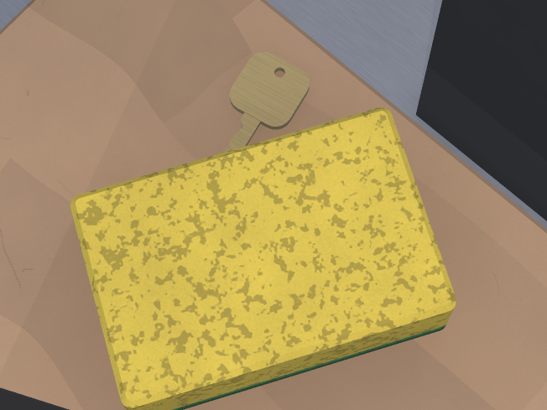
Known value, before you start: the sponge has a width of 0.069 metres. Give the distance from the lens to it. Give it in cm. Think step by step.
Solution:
True size = 6.9 cm (from the question)
Edges: (227, 151), (296, 374)
Apparent size = √((296 - 227)² + (374 - 151)²) = 233 px
Focal length ≈ 1520 px
Depth = focal length · true size / apparent size = 1520 · 6.9 / 233 = 45.0 cm
